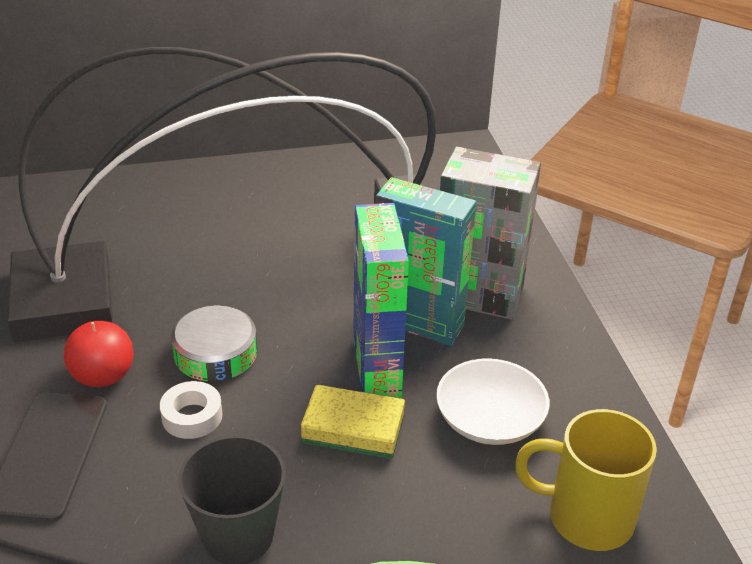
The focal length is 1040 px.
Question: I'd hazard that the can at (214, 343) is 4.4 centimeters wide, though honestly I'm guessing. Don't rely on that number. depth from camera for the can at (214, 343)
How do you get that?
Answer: Real span ~ 8.3 cm
Edge pixels: (172, 346), (256, 340)
Span in the image = sqrt((256 - 172)**2 + (346 - 340)**2) = 84 px
Depth = focal length * real span / span in the image = 1040 * 8.3 / 84 = 102.8 cm
